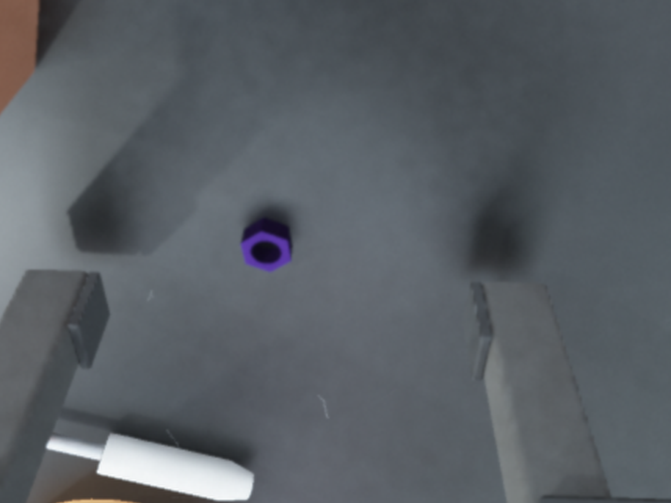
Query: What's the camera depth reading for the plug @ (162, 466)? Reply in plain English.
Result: Somewhere near 19.5 cm.
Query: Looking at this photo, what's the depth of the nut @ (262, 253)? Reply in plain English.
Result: It's about 15.2 cm away.
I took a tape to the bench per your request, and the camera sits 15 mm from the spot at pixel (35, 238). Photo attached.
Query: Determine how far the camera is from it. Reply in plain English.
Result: I think there's been a mix-up: it looks like 15.4 cm, not 15 mm.
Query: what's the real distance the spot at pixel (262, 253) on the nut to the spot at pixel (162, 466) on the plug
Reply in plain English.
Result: 7.7 cm
